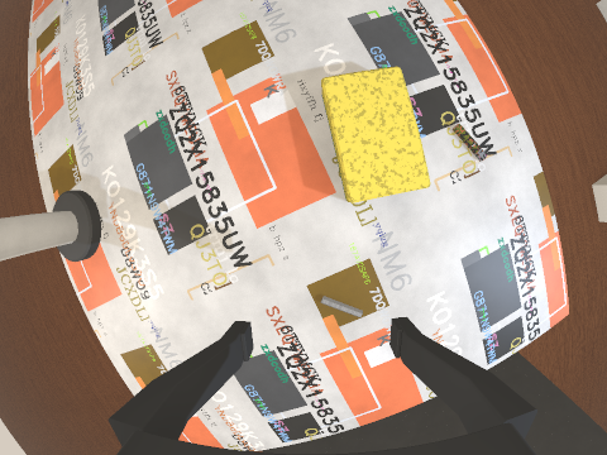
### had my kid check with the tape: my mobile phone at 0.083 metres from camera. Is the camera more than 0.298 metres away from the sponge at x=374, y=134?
Nope

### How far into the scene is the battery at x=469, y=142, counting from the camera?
0.242 metres

